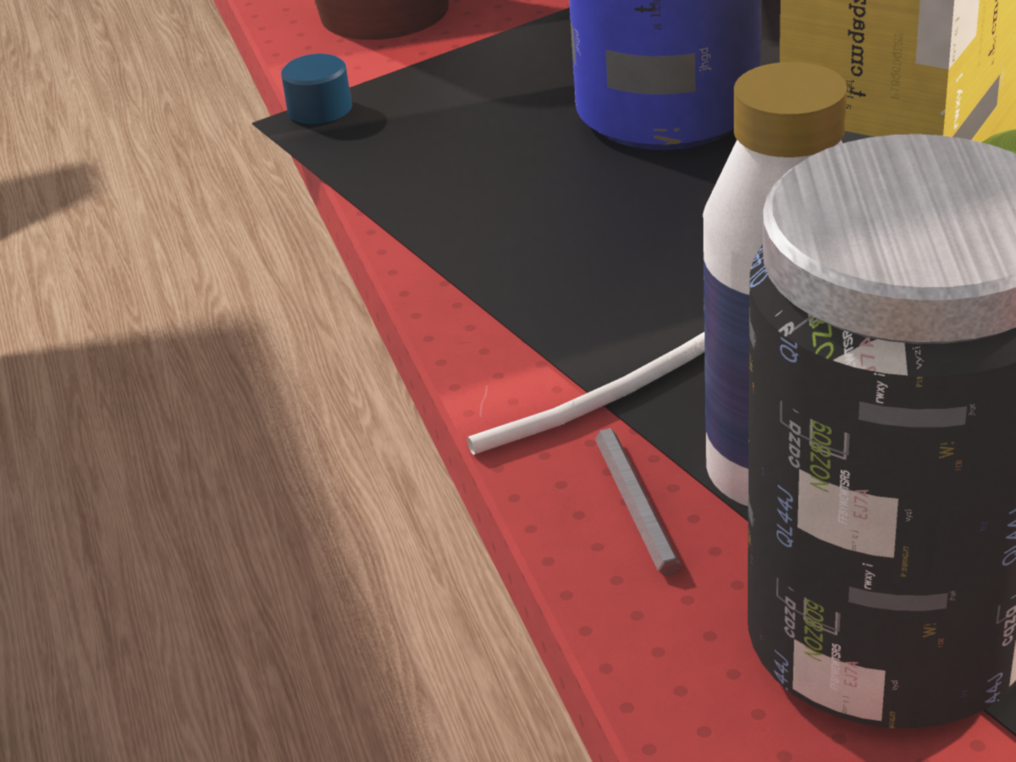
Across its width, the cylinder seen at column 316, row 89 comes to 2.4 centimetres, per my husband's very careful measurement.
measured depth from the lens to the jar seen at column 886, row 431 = 33.7 centimetres.
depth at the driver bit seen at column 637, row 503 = 45.4 centimetres.
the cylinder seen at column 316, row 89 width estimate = 2.4 centimetres.
